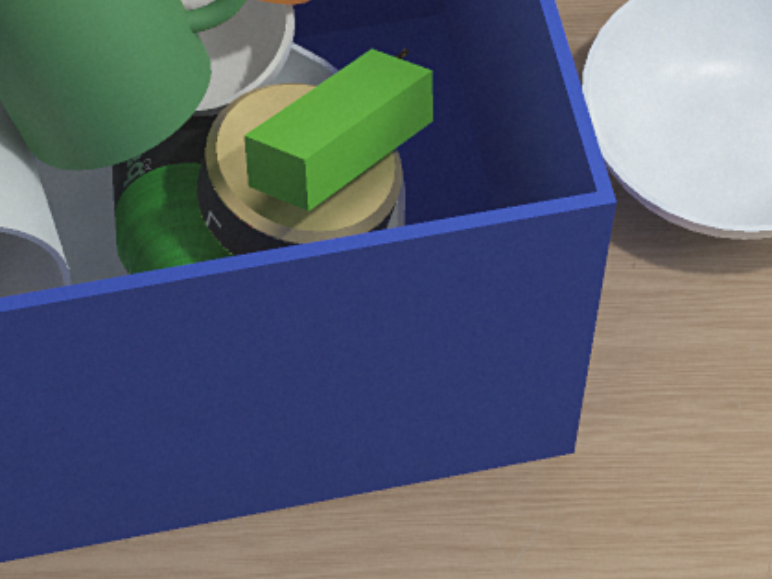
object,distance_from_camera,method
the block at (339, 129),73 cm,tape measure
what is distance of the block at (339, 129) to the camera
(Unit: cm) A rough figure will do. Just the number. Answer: 73
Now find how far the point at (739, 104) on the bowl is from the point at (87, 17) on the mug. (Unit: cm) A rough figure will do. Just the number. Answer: 30
